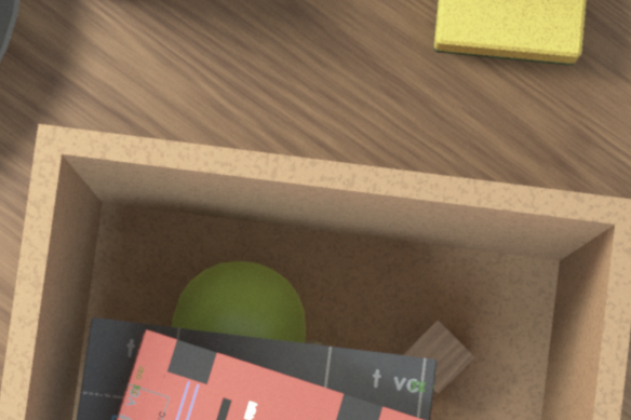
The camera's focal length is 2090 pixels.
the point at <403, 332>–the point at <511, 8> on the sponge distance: 20 cm
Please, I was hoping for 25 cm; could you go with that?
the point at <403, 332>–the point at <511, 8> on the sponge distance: 20 cm
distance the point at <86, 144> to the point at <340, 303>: 26 cm
